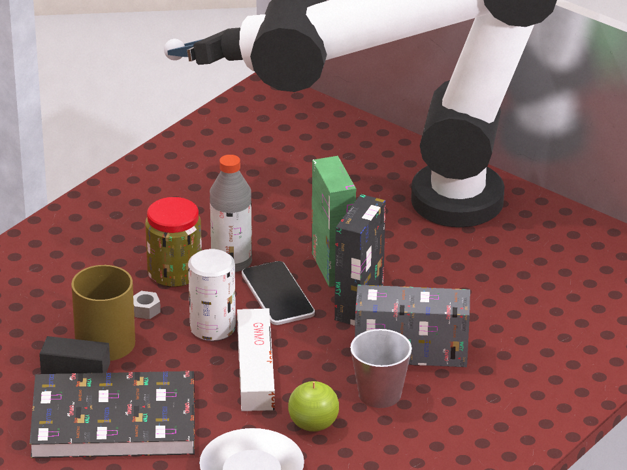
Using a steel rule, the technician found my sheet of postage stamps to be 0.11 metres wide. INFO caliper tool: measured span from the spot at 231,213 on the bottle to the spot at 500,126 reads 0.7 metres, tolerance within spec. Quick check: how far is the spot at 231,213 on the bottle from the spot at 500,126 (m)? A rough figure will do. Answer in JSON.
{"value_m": 0.7}
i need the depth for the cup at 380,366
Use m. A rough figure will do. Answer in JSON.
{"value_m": 4.8}
